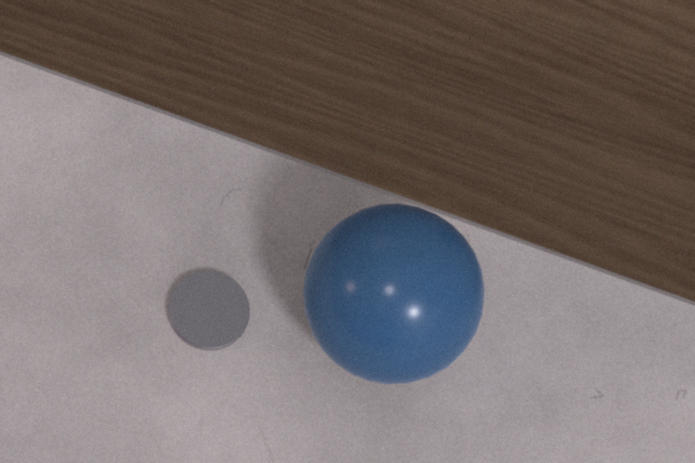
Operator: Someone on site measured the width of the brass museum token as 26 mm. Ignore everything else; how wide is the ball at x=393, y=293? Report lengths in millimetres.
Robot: Around 42 mm
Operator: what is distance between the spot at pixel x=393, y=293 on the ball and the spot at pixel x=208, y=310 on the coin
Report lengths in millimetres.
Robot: Around 55 mm
